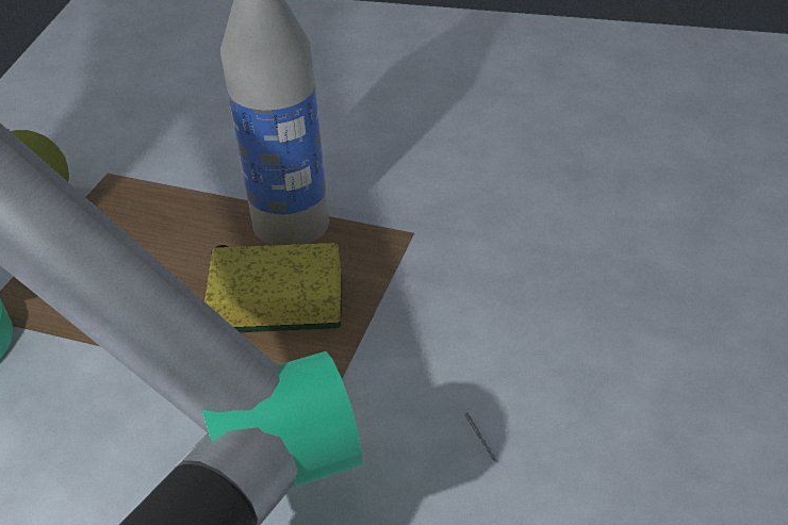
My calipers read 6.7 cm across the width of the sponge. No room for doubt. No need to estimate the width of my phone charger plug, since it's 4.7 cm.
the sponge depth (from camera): 66.9 cm
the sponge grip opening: 6.7 cm
